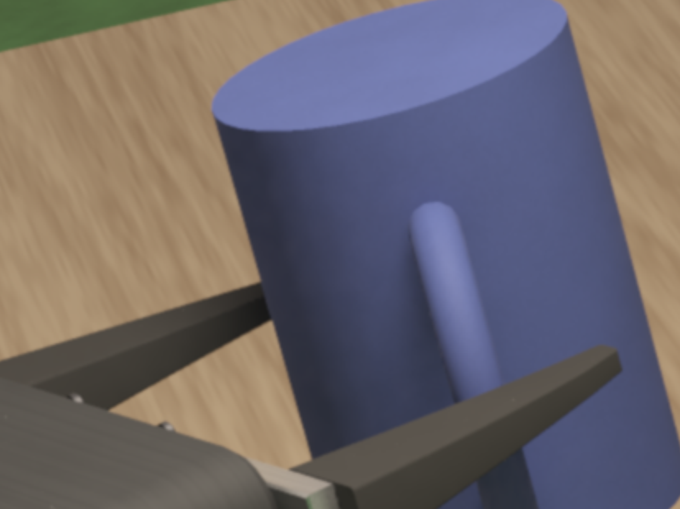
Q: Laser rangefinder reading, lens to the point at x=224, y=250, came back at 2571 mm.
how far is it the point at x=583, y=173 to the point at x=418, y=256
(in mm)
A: I get 60 mm.
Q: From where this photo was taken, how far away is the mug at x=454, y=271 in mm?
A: 1375 mm.
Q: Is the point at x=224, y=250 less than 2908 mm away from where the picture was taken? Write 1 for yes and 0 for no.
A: 1
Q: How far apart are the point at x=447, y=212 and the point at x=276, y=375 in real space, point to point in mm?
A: 1036 mm
